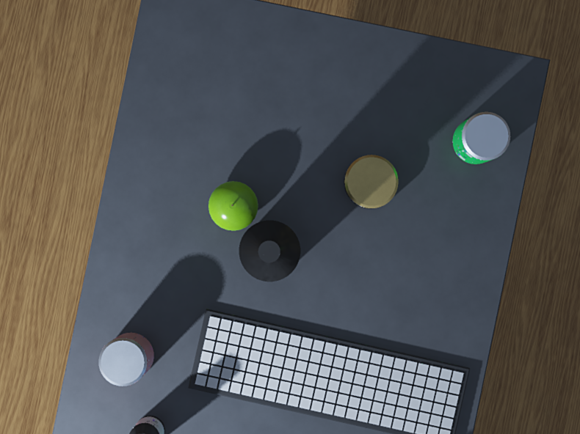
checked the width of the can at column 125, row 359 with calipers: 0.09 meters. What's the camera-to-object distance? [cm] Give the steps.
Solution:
Physical size ≈ 9.0 cm (given)
Edge pixels: (106, 378), (145, 339)
Size in the image = sqrt((145 - 106)^2 + (378 - 339)^2) = 55 px
Focal length ≈ 1240 px
Distance = focal length * physical size / size in the image = 1240 * 9.0 / 55 = 202.9 cm
